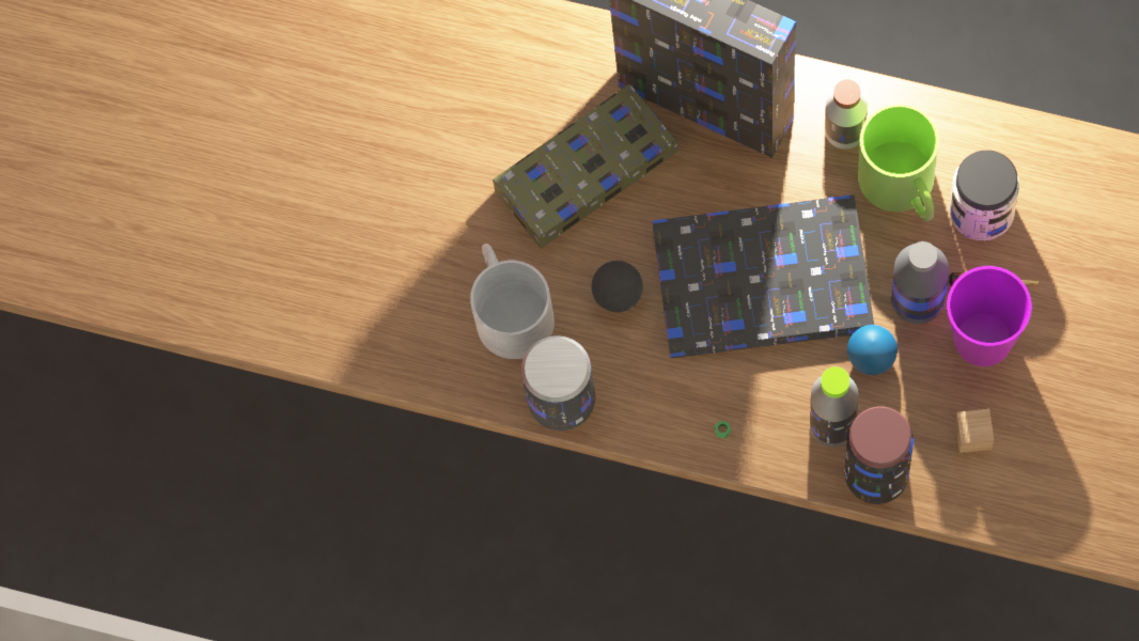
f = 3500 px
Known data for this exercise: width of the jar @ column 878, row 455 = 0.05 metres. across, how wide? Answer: 0.05 metres.
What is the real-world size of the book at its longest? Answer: Around 0.17 metres.
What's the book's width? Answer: Around 0.12 metres.
